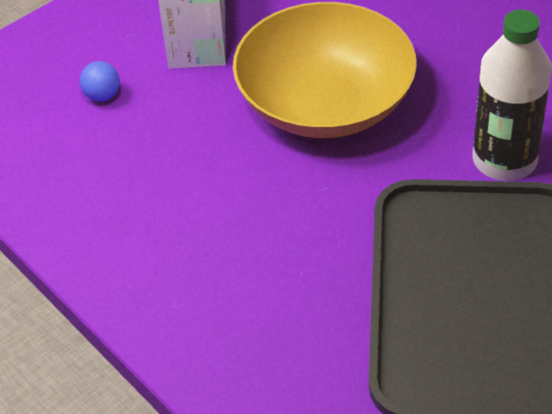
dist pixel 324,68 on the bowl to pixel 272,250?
Roughly 23.7 centimeters
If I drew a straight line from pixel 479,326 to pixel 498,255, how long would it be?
Roughly 8 centimeters
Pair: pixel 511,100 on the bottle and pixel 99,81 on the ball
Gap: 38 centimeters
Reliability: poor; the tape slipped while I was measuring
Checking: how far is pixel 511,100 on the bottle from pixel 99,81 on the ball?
Roughly 40.6 centimeters
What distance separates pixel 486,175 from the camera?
Roughly 124.1 centimeters
